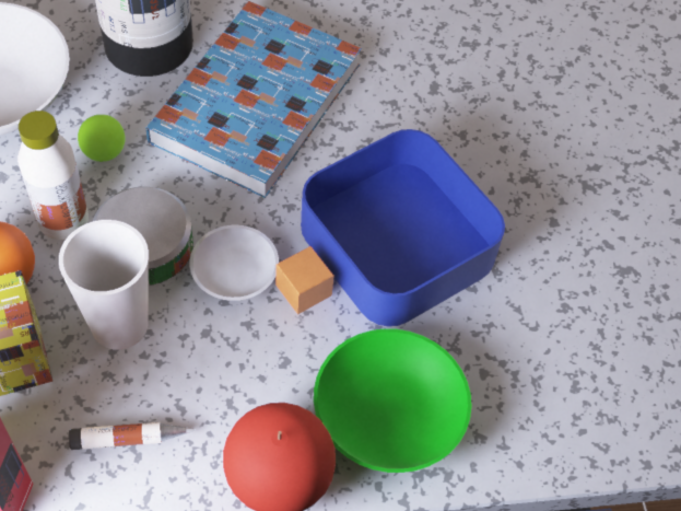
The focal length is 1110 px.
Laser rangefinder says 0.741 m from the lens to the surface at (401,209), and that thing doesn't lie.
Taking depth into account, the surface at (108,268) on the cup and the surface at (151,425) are 0.099 m apart.
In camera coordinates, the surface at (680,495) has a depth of 0.663 m.
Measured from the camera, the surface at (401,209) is 0.741 m away.
